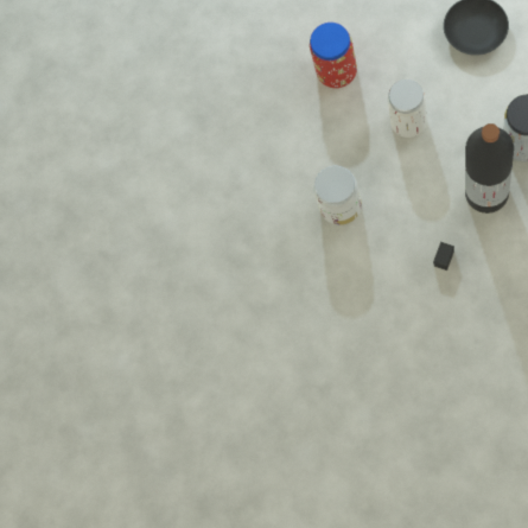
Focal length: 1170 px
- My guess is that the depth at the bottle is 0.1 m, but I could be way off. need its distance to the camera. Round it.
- The camera sees the bottle at a depth of 2.1 m.
